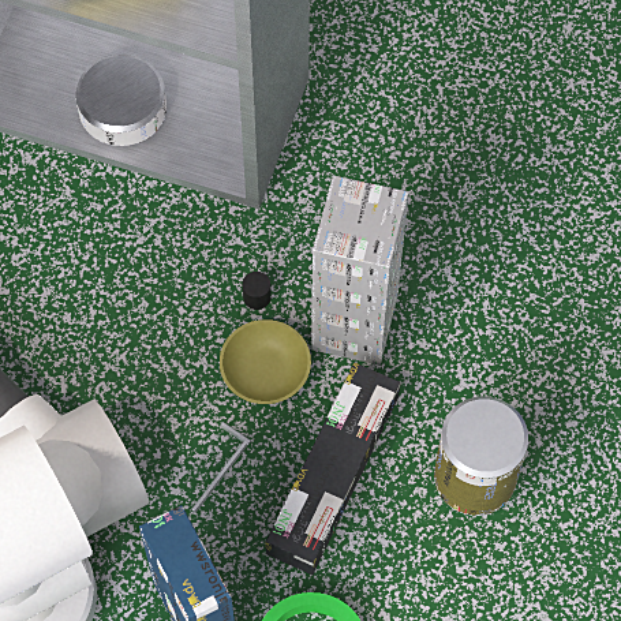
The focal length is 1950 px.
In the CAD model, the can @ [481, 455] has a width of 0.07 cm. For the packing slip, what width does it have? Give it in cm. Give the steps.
0.07 cm can't be right, so I'll go by the picture.
Depth ≈ 165.3 cm
Endpoints: (440, 446), (520, 466)
Size in pixels = √((520 − 440)² + (466 − 446)²) = 82 px
Actual size = depth × size in pixels ÷ focal length = 165.3 × 82 ÷ 1950 = 7.0 cm
